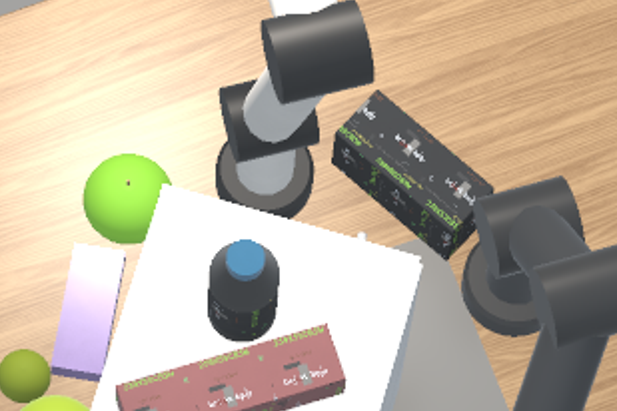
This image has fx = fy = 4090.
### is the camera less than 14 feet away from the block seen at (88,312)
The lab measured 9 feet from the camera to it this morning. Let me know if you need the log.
Yes.

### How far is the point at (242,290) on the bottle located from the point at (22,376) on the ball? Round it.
1 foot.

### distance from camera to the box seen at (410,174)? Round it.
9 feet.

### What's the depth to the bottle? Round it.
8 feet.

